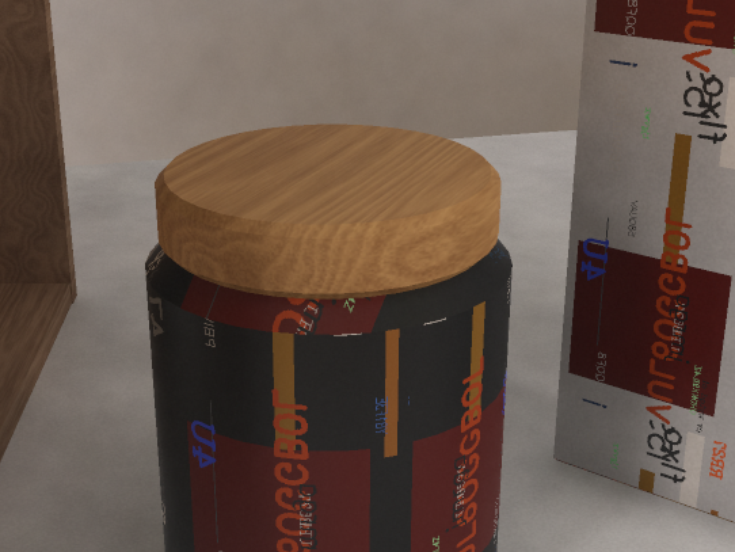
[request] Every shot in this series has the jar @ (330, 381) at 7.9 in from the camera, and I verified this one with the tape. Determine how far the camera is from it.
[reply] 7.9 in.
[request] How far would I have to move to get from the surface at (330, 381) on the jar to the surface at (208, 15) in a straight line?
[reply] 19.6 in.
